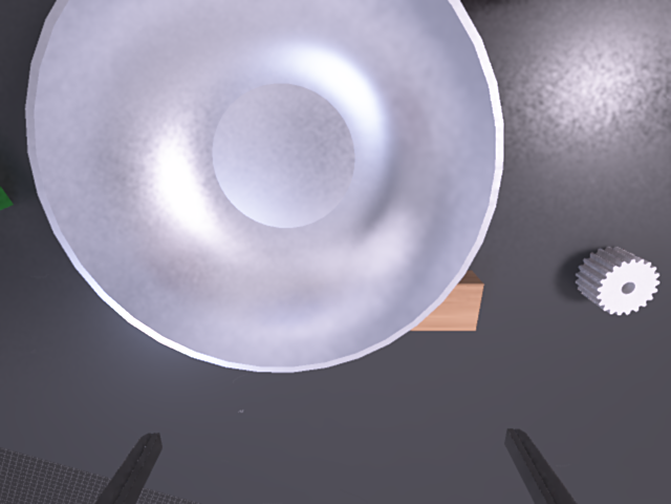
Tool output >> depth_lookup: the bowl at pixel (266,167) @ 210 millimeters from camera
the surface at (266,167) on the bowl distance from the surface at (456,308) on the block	131 millimeters
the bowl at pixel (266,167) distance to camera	210 millimeters
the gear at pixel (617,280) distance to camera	223 millimeters
